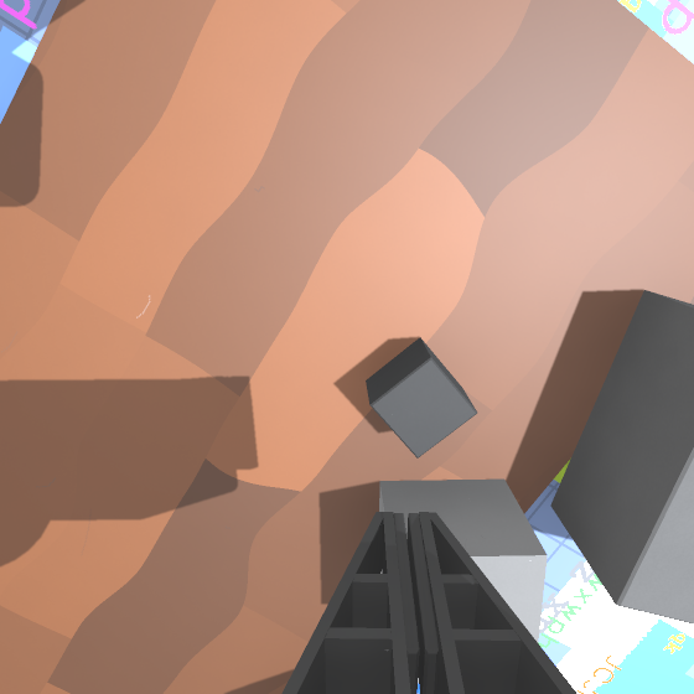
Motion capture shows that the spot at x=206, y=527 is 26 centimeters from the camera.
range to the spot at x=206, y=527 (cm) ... 26
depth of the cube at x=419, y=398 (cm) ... 21.6
